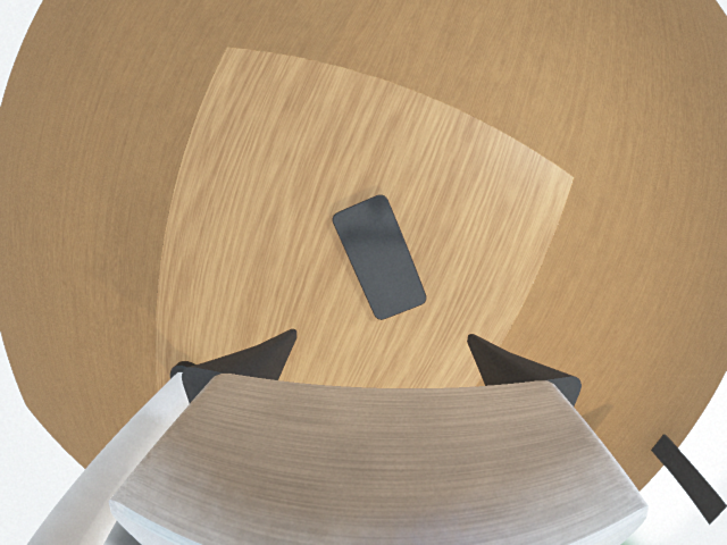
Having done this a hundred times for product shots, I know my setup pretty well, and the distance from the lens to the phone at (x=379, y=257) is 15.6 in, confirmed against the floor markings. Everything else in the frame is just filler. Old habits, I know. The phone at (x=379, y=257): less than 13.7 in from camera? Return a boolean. False
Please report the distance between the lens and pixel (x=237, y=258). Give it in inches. Around 16.4 in
